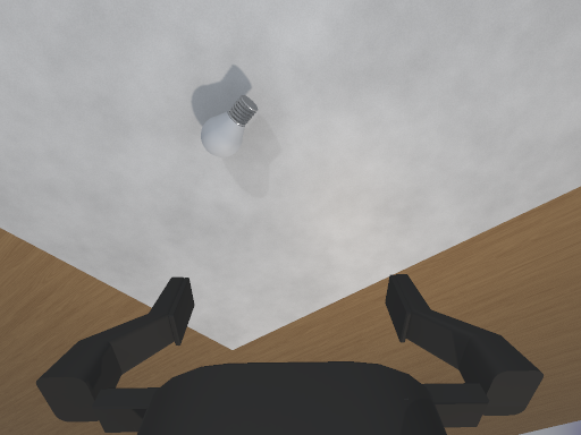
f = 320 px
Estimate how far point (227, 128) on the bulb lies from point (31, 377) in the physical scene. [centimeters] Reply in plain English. My estimate is 279 cm.
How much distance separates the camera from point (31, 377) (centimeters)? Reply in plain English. 212.4 cm.
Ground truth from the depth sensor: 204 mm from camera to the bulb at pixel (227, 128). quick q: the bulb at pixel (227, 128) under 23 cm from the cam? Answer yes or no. yes
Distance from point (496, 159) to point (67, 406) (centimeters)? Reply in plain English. It comes to 29.7 cm.
